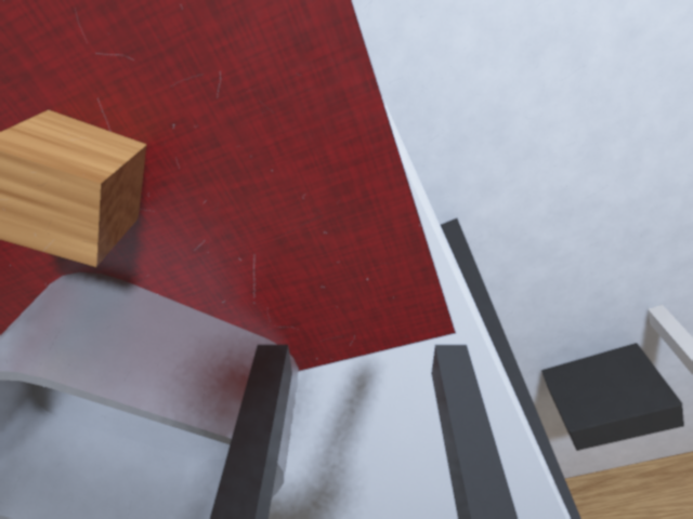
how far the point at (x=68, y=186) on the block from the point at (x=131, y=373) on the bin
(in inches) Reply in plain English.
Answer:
3.4 inches
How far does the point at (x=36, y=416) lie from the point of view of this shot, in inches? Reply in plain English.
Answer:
I'd say 10.8 inches.
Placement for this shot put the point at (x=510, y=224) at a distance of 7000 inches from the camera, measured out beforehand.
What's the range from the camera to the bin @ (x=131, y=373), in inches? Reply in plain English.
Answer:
It's 7.3 inches away.
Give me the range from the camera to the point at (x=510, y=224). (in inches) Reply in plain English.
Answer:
7000 inches can't be right. It looks like about 41.3 inches.
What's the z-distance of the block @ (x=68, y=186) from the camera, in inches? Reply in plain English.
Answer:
Its depth is about 5.7 inches.
